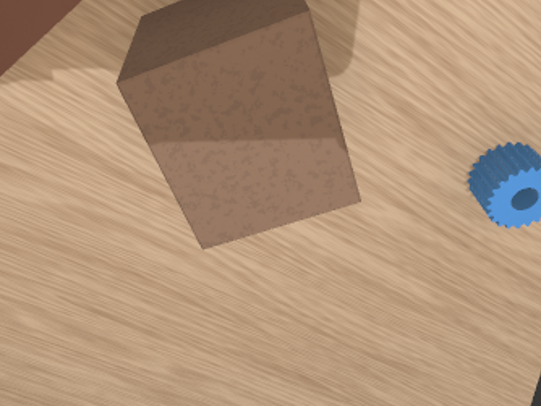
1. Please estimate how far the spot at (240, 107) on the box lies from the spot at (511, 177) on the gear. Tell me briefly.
~136mm
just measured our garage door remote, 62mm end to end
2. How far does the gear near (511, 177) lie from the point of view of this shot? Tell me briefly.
Maybe 236mm.
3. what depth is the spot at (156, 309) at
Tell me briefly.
The camera is 295mm from the spot at (156, 309).
